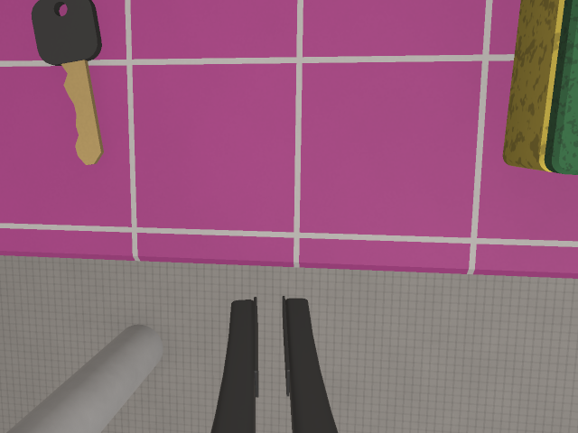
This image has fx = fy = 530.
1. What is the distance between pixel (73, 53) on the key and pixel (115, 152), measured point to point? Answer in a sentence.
Taking depth into account, pixel (73, 53) on the key and pixel (115, 152) are 30 millimeters apart.
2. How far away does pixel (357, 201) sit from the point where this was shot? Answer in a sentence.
Relative to the camera, pixel (357, 201) sits at a depth of 150 millimeters.
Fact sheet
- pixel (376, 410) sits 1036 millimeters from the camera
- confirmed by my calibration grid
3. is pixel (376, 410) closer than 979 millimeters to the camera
No
